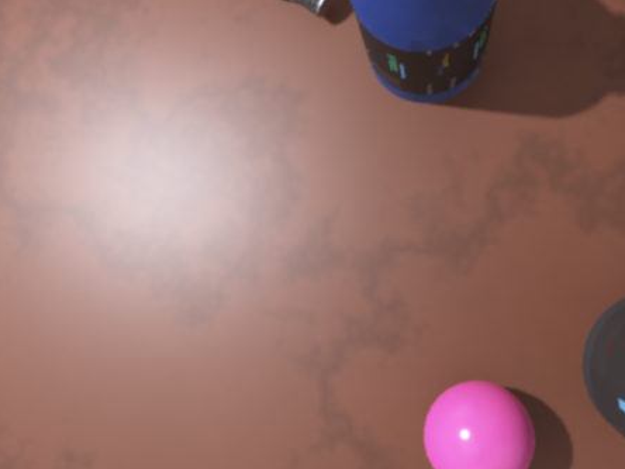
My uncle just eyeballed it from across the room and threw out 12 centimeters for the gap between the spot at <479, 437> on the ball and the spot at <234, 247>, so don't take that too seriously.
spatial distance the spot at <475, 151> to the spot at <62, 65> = 19.7 centimeters
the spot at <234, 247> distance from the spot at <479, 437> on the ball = 13.4 centimeters
